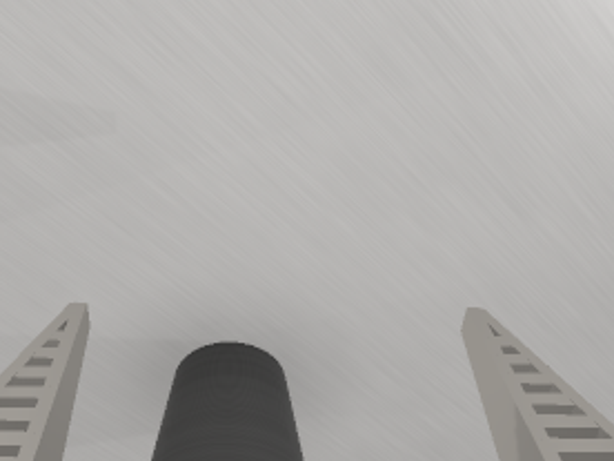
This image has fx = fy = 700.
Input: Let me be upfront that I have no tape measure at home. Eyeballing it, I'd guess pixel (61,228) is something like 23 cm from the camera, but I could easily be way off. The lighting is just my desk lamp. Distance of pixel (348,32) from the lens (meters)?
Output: 0.211
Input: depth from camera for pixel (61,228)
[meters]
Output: 0.245
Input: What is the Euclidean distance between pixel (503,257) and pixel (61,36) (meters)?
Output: 0.172
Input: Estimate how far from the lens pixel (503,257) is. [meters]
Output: 0.266
